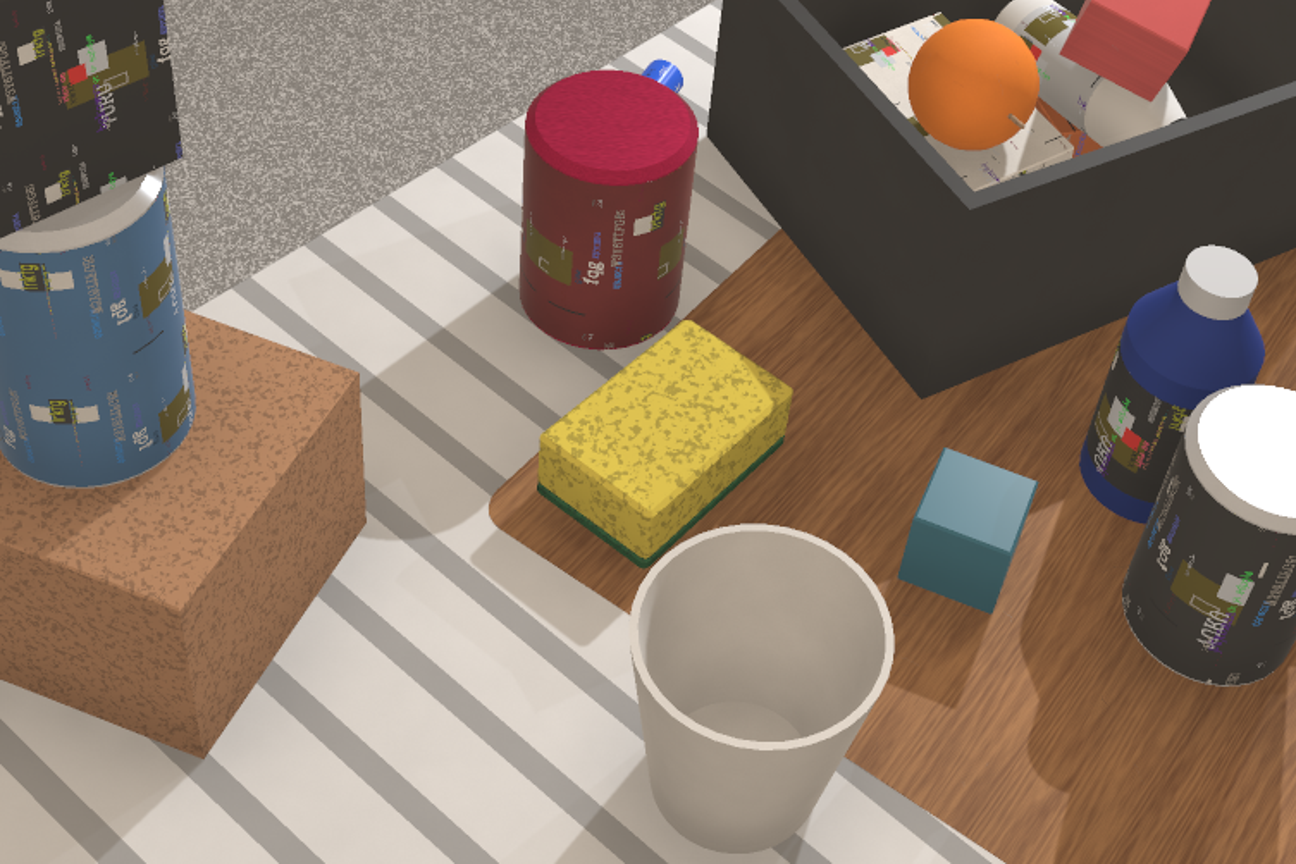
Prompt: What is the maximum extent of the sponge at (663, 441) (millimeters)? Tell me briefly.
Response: Around 100 millimeters long.

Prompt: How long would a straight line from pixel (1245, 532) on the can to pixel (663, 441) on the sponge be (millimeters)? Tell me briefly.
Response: About 238 millimeters, straight-line.

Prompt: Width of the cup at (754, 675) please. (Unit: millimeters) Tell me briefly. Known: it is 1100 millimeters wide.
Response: I think there's been a mix-up: it looks like 86 millimeters, not 1100 millimeters.

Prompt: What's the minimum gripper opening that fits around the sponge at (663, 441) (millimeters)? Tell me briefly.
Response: It measures about 68 millimeters.

